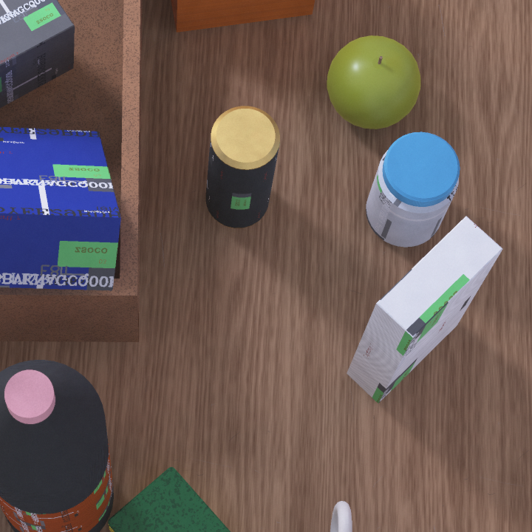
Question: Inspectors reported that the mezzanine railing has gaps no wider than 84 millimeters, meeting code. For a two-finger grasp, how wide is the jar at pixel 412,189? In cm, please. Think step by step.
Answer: Distance: about 126.1 cm
Edge pixels: (376, 172), (449, 206)
Size in the image = sqrt((449 - 376)^2 + (206 - 172)^2) = 81 px
Focal length: about 1610 px
True size = distance * size in the image / focal length = 126.1 * 81 / 1610 = 6.3 cm
